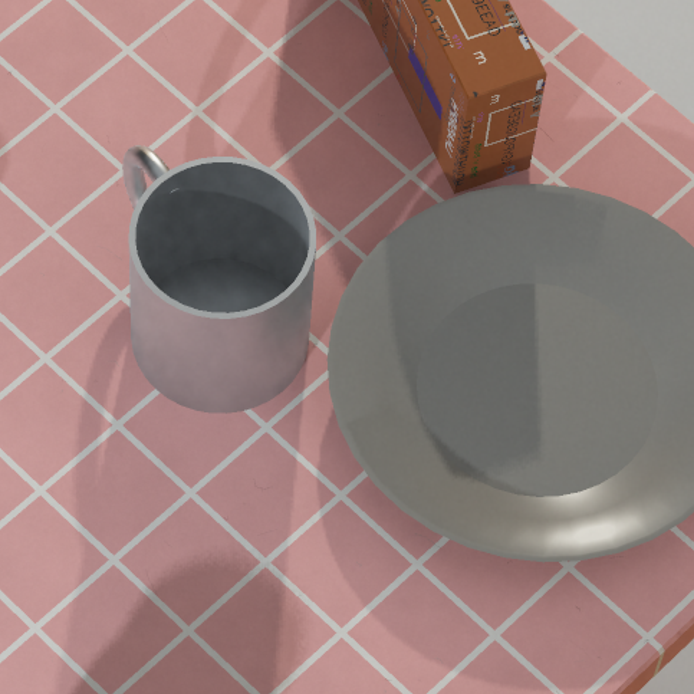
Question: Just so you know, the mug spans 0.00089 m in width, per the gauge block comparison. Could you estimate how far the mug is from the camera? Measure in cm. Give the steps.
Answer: 0.00089 m can't be right, so I'll go by the picture.
Real size ≈ 8.2 cm
Opposite edges: (130, 279), (312, 279)
Size in the image = 312 − 130 = 182 px
Focal length ≈ 3320 px
Distance from the camera = focal length × real size / size in the image = 3320 × 8.2 / 182 = 149.6 cm
